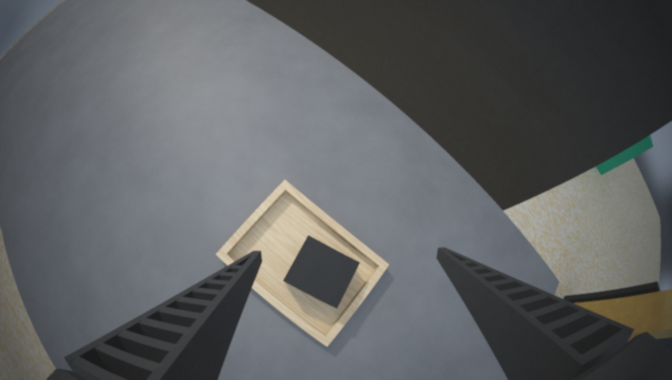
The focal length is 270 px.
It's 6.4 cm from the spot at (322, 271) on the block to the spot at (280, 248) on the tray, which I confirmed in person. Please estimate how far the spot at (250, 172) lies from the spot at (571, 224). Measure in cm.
296.6

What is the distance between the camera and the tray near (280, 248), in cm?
30.6

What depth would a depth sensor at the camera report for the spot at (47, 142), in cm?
27.8

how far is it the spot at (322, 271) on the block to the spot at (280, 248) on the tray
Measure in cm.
6.4

